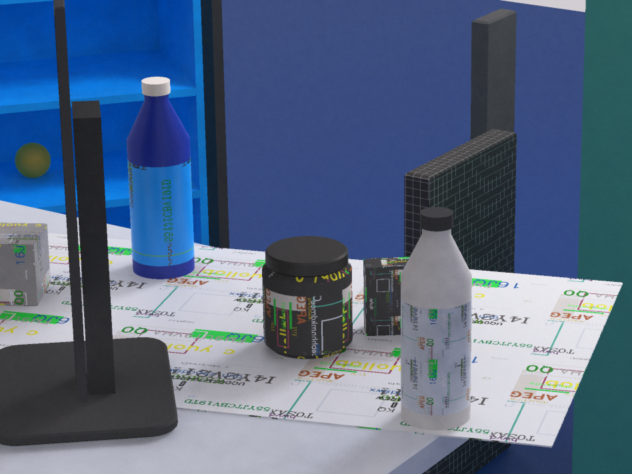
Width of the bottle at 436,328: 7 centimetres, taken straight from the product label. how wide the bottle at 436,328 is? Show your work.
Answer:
True size ≈ 7.0 cm (from the question)
No estimate is needed, so the answer is 7.0 cm.
